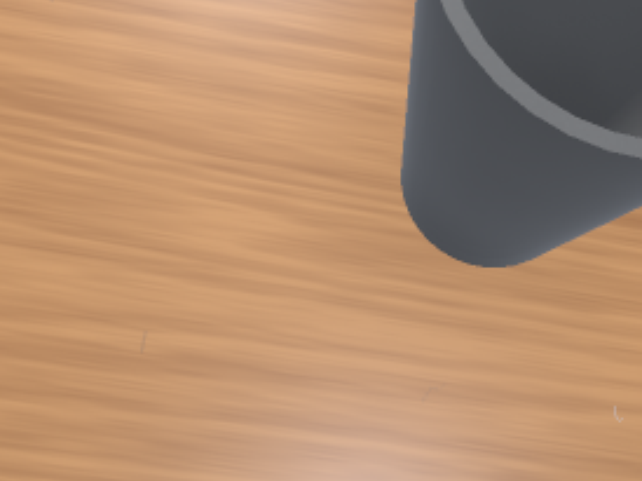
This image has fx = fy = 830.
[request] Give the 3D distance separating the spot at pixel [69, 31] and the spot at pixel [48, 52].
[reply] 0.3 inches
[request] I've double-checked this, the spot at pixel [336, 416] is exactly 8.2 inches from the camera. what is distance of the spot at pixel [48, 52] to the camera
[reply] 9.1 inches
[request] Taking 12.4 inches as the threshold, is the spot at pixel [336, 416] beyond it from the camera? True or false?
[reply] false
